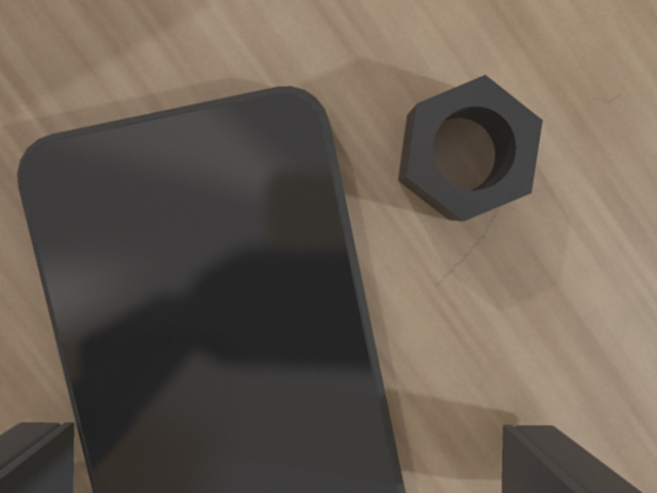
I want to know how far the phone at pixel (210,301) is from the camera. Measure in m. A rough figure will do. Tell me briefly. Its depth is about 0.11 m.
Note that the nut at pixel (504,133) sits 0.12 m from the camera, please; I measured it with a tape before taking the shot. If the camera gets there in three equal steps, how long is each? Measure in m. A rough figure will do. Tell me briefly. That comes to 0.04 m.
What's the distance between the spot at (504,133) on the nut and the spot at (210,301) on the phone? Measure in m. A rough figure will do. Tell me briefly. It comes to 0.08 m.
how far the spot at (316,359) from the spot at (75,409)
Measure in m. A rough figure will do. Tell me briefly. It comes to 0.06 m.
